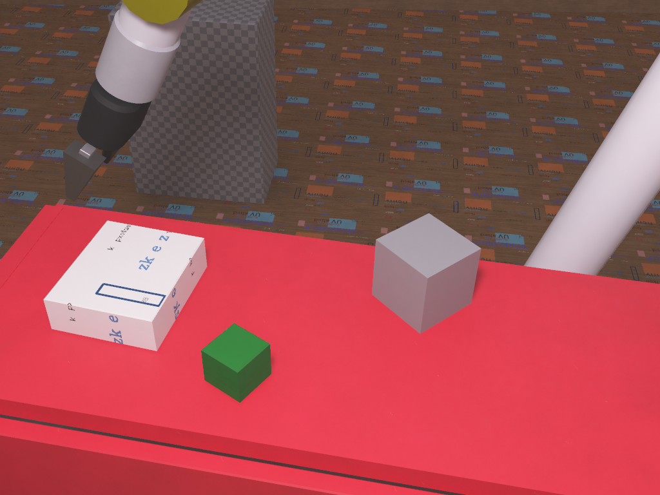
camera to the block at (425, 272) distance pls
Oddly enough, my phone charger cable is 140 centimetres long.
roughly 47.5 centimetres
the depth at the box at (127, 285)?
roughly 49.1 centimetres
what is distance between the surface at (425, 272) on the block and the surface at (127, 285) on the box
roughly 18.6 centimetres
